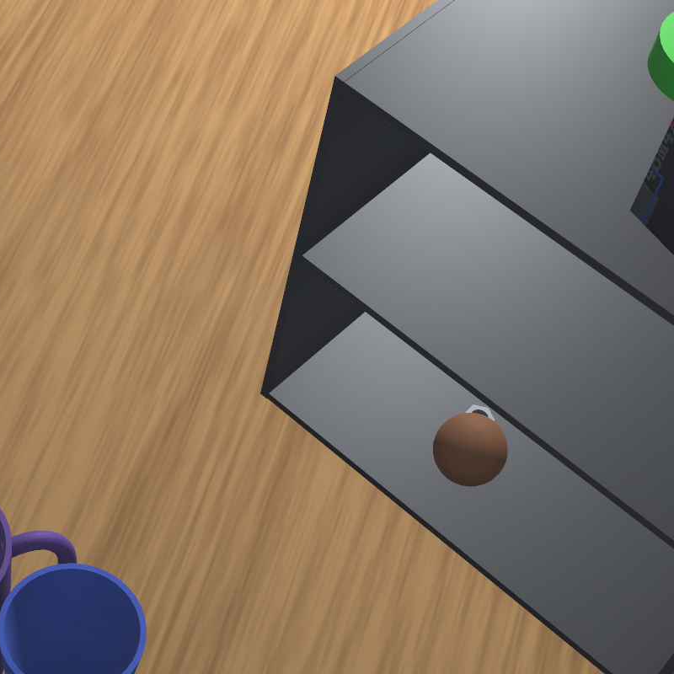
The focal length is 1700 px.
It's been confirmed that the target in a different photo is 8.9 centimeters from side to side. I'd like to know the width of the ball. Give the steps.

Distance from the camera ~ 97.6 cm
Opposite edges: (444, 423), (496, 475)
Apparent size = sqrt((496 - 444)**2 + (475 - 423)**2) = 74 px
True size = distance from the camera * apparent size / focal length = 97.6 * 74 / 1700 = 4.2 cm
